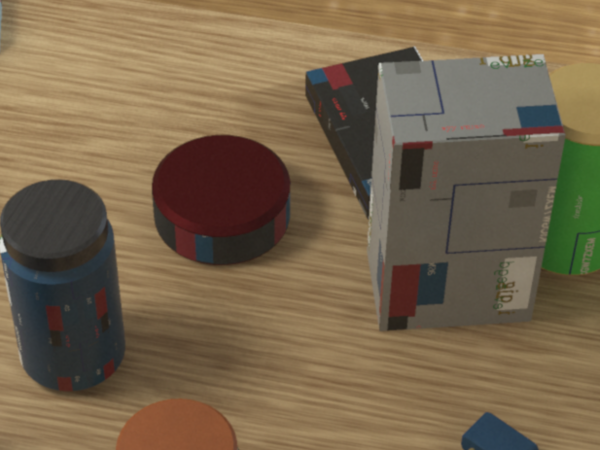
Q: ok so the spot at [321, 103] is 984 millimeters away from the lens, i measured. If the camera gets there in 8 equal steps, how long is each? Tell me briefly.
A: It works out to 123 millimeters.
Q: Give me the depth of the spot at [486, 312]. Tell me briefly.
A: 893 millimeters from the camera.
